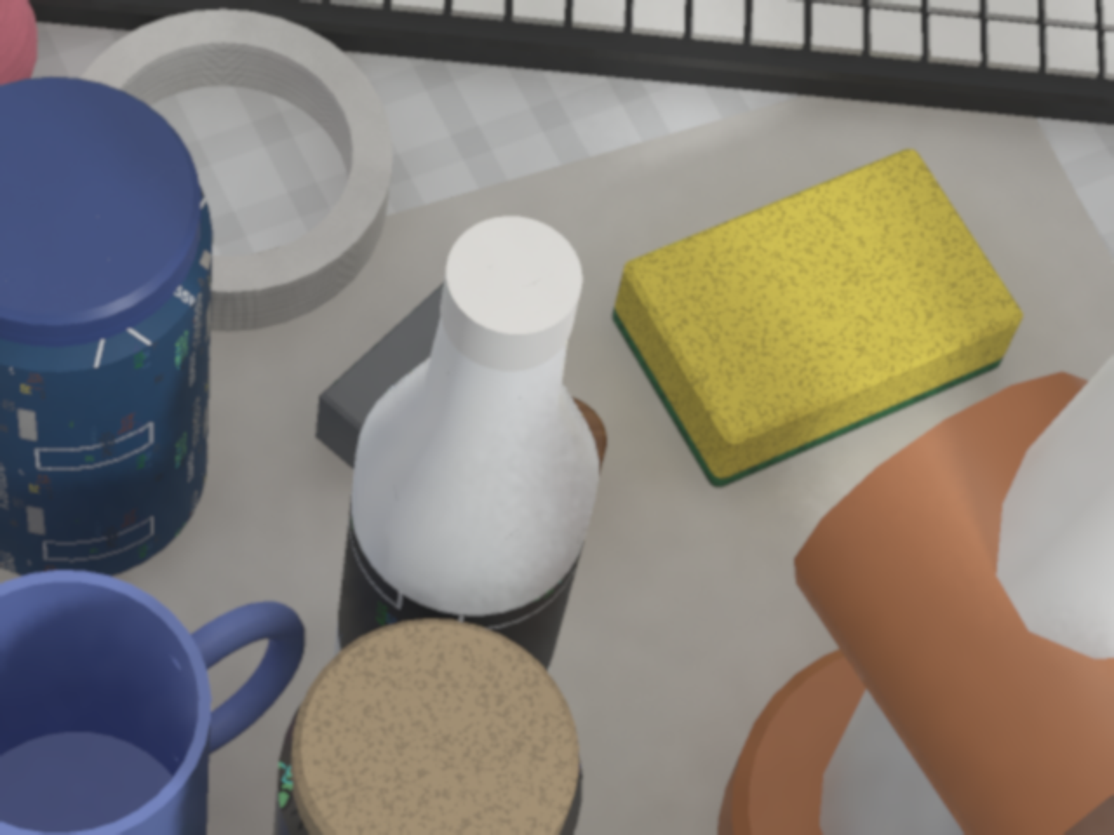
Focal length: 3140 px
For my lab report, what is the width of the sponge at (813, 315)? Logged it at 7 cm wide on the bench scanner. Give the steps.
Actual span = 7.0 cm (as stated)
There's nothing to calculate: the width is 7.0 cm.
